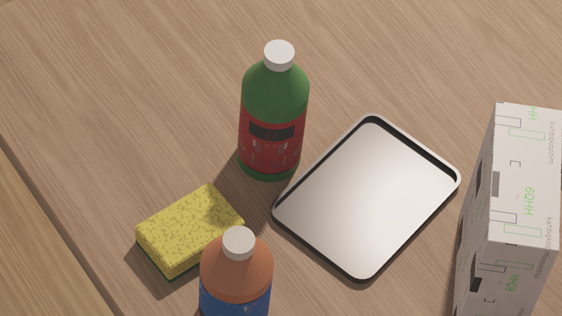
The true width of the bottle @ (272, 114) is 0.07 meters.
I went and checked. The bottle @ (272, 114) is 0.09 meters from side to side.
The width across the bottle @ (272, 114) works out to 0.09 meters.
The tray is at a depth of 2 meters.
